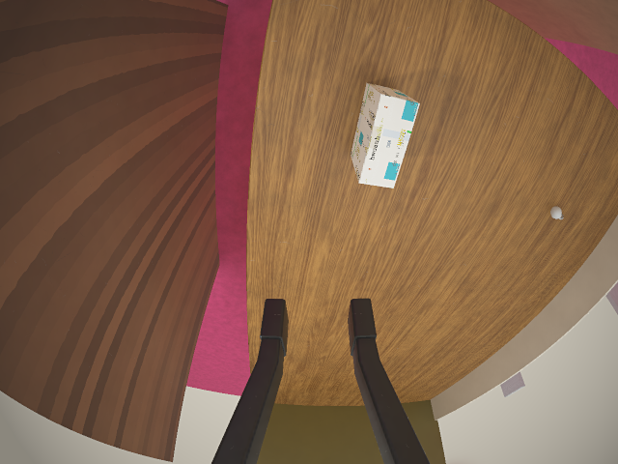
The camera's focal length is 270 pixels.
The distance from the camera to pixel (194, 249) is 121.1cm.
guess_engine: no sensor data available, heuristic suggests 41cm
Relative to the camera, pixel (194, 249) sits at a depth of 121.1cm.
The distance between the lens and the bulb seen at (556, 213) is 39.5cm.
